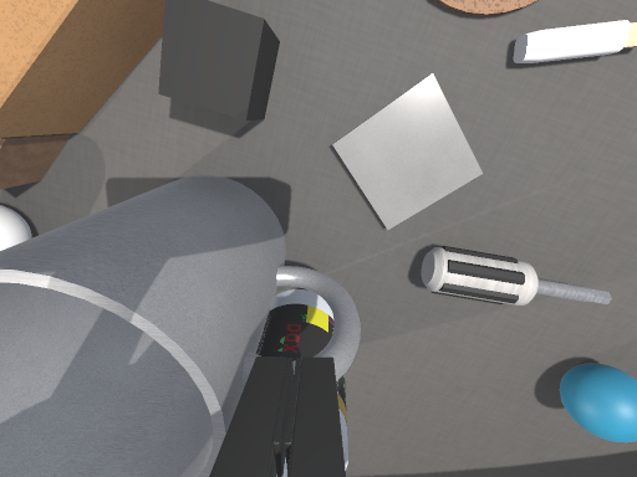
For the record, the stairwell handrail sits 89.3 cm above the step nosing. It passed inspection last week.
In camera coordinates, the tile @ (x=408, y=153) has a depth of 14 cm.
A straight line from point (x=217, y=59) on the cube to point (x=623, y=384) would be 24.8 cm long.
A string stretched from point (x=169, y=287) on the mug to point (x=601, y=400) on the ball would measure 21.8 cm.
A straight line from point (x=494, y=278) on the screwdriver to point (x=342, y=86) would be 11.4 cm long.
